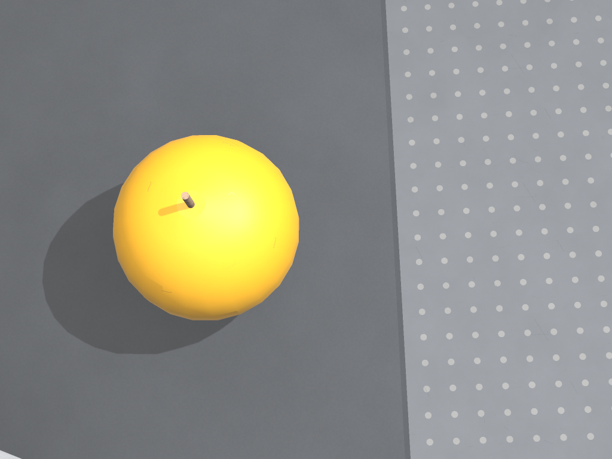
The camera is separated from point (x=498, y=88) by 1277 millimetres.
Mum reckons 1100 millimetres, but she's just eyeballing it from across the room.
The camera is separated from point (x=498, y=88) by 1277 millimetres.
